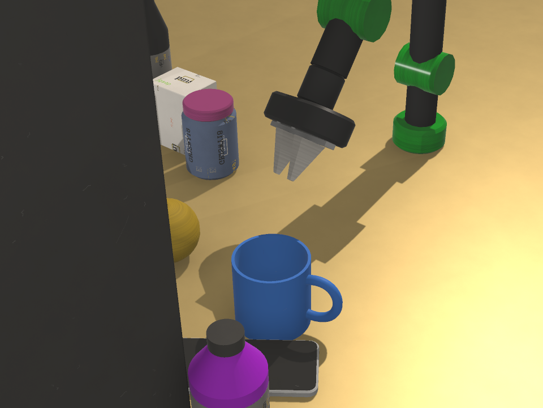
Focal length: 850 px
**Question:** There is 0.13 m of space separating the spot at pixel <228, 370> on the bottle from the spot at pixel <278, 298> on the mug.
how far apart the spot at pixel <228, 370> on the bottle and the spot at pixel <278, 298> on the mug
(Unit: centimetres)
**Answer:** 13 centimetres

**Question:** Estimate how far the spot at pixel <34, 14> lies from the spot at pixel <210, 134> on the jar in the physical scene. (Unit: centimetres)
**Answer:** About 48.2 centimetres

